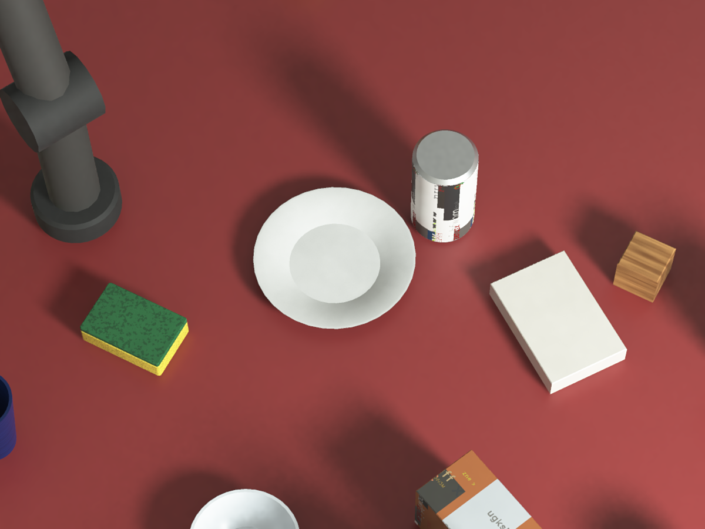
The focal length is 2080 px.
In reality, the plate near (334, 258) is 0.17 m wide.
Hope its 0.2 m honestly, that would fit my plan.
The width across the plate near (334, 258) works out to 0.17 m.
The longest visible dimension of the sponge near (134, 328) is 0.1 m.
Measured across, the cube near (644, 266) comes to 0.05 m.
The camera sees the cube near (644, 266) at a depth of 2.09 m.
